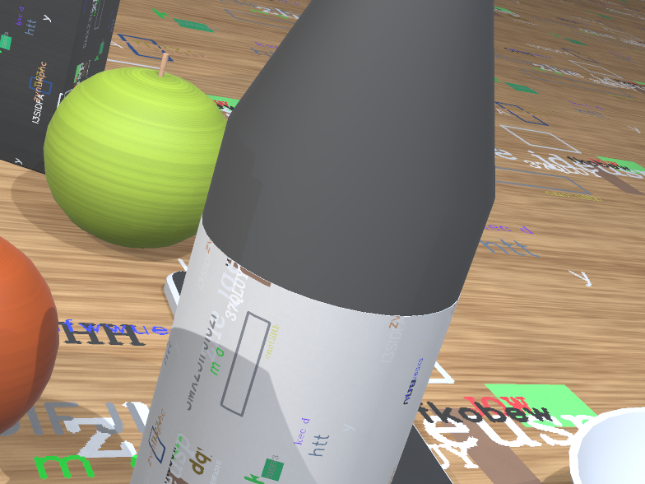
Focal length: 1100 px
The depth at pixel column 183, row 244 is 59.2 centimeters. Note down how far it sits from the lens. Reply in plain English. The depth at pixel column 183, row 244 is 59.2 centimeters.
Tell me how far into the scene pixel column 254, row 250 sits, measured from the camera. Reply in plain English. Pixel column 254, row 250 has a depth from the camera of 25.1 centimeters.
